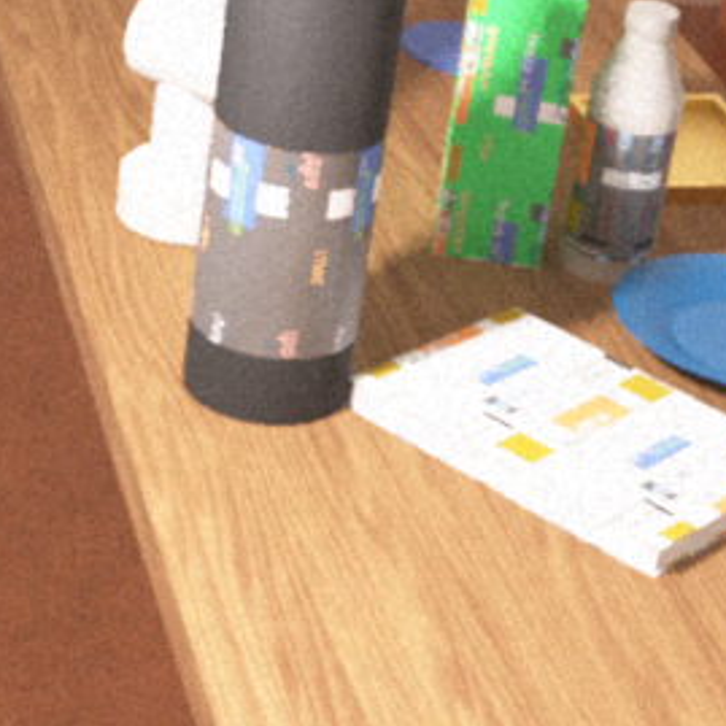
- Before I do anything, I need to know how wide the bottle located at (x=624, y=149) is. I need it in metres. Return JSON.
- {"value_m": 0.05}
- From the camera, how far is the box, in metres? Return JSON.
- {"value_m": 1.52}
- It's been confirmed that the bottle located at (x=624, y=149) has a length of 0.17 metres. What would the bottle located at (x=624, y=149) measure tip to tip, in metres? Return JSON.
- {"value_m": 0.17}
